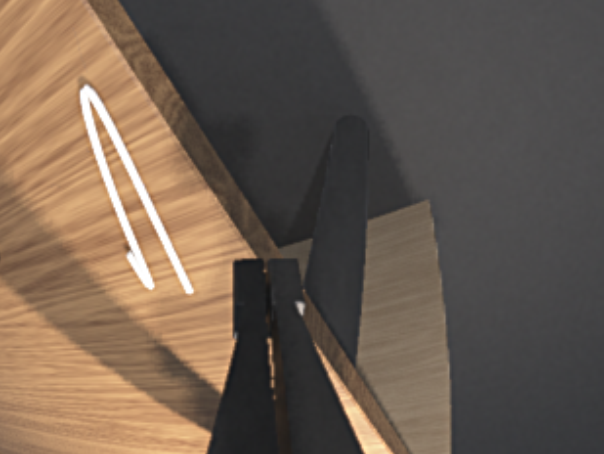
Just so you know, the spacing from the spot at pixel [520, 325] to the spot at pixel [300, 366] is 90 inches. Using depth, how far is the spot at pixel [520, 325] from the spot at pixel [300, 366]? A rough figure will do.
90 inches
